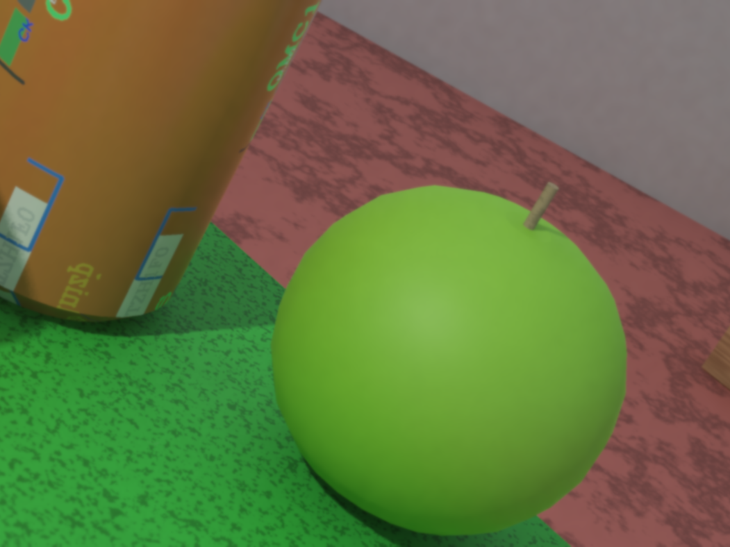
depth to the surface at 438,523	317 mm
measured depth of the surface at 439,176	2869 mm
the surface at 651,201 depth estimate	3363 mm
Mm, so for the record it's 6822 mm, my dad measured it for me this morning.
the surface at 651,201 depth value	6822 mm
